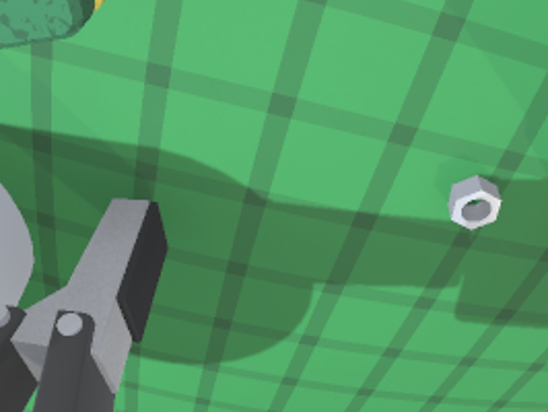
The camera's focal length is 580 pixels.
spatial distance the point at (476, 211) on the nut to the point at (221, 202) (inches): 2.1
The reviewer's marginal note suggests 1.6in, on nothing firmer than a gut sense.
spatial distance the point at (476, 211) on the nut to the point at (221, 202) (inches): 2.1
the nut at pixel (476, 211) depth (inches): 4.6
